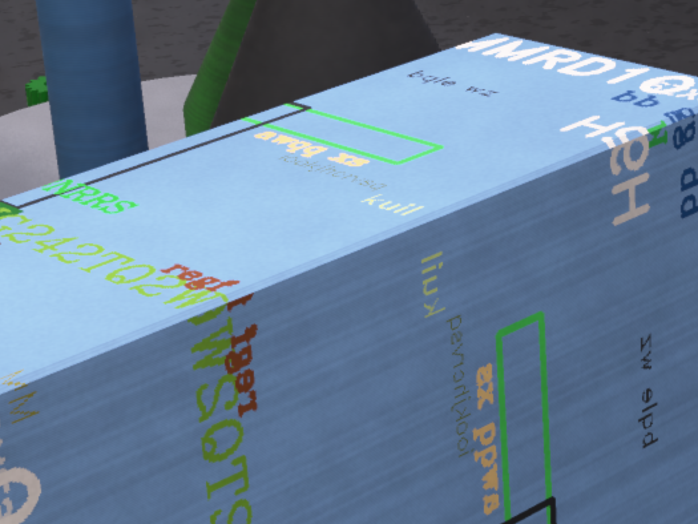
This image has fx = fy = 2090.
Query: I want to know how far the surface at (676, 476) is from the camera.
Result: about 0.341 m
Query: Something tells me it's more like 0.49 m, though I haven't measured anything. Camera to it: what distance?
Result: about 0.341 m
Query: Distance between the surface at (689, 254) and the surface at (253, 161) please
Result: about 0.071 m
